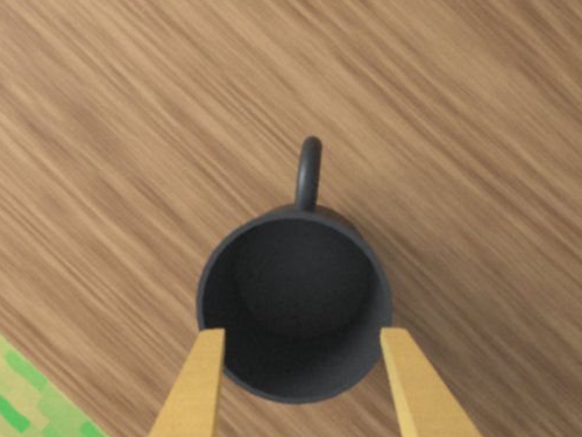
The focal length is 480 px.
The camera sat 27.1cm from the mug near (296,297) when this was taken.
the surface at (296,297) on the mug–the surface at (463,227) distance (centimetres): 9.9
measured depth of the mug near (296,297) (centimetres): 27.1
